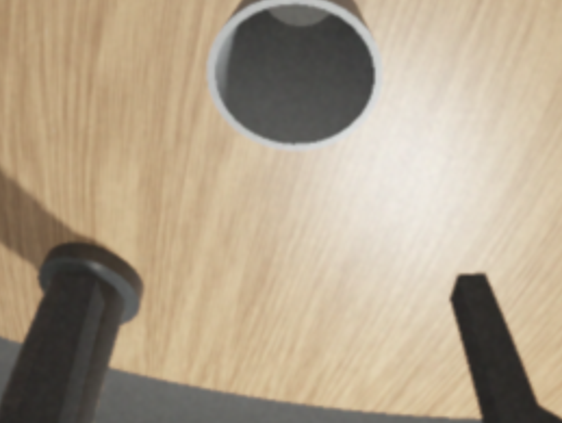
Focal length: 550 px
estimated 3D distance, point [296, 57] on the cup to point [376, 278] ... 21.8cm
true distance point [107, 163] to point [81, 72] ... 7cm
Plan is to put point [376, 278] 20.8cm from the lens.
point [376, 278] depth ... 42.5cm
